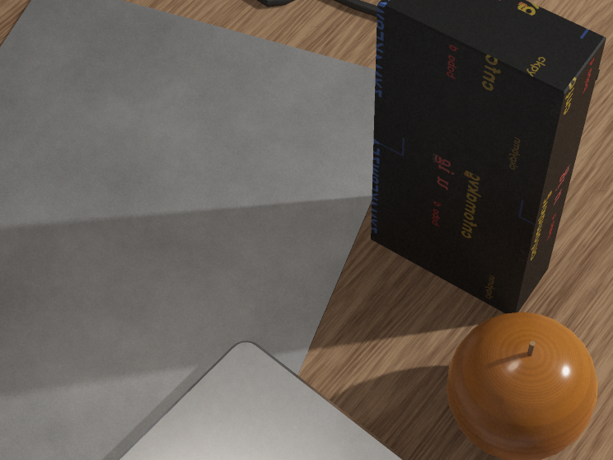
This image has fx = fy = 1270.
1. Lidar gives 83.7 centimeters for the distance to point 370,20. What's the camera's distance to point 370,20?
Point 370,20 has a depth from the camera of 83.7 centimeters.
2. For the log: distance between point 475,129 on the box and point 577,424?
The vector from point 475,129 on the box to point 577,424 has a length of 15.5 centimeters.
